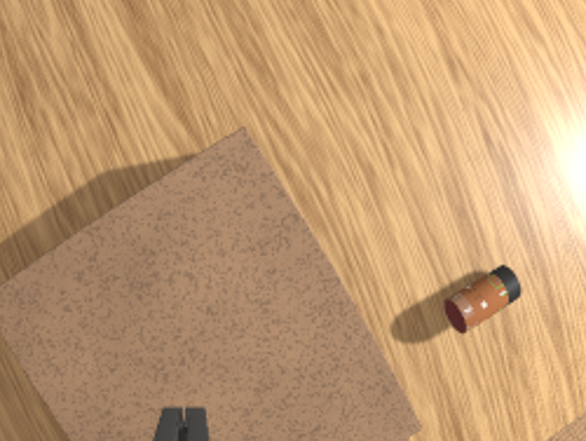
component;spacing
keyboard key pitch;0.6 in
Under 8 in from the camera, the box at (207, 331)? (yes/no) no
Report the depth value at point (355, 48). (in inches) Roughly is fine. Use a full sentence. Along the camera's viewing axis, point (355, 48) is 13 in out.
